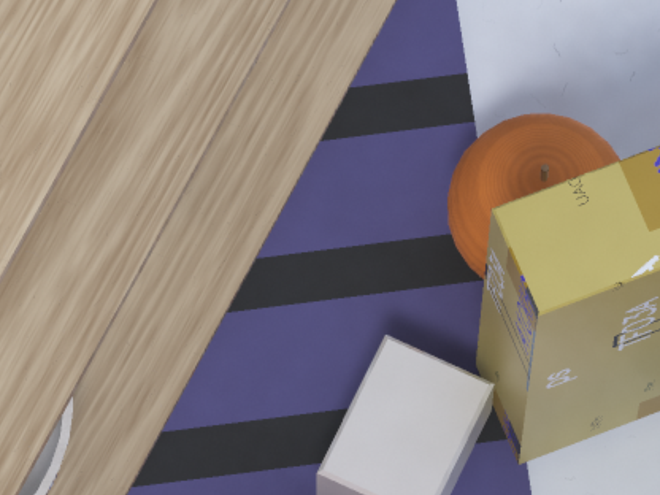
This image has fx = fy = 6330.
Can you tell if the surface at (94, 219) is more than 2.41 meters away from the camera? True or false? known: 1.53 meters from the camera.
false
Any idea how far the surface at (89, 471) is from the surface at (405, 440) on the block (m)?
0.09 meters
